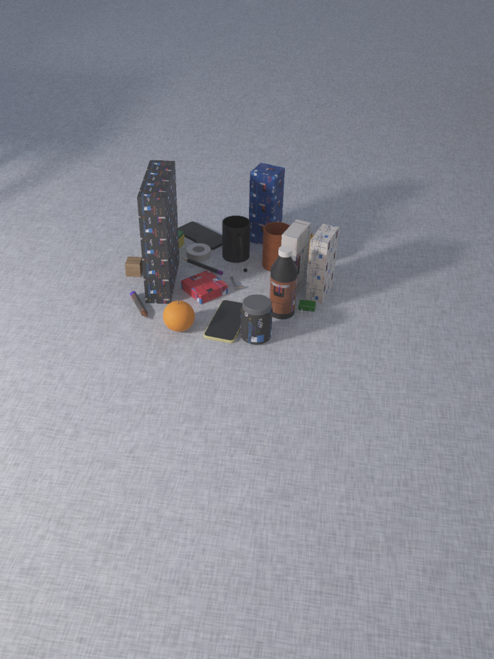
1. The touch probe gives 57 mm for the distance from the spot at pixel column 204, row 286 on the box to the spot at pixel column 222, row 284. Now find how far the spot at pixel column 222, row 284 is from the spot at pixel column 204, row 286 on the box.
57 mm.
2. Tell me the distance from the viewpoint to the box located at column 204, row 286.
2112 mm.
